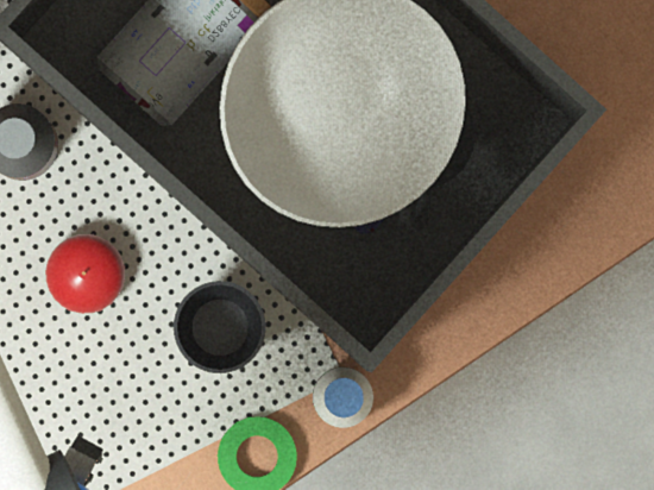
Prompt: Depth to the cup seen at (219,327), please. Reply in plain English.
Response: Roughly 14.8 feet.

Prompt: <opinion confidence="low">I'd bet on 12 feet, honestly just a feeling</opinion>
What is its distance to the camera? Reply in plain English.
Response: About 14.8 feet.

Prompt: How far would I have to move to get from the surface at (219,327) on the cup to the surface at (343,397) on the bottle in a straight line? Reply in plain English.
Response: Roughly 0.5 feet in a straight line.

